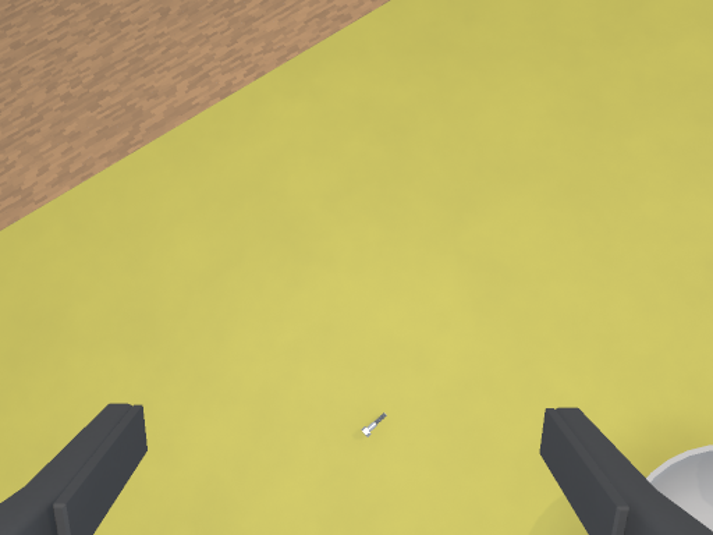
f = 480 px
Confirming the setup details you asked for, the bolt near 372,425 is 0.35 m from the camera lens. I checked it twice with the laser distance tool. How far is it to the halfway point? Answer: 0.175 m
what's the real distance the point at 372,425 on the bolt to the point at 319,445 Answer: 0.042 m
